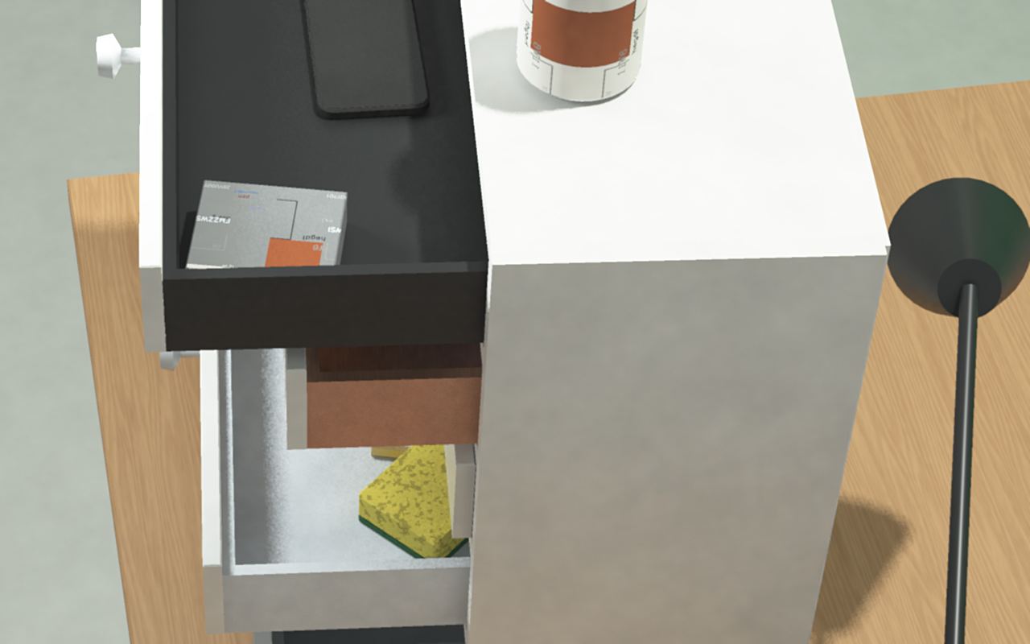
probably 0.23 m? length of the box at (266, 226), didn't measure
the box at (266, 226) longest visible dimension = 0.09 m
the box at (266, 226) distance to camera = 1.68 m
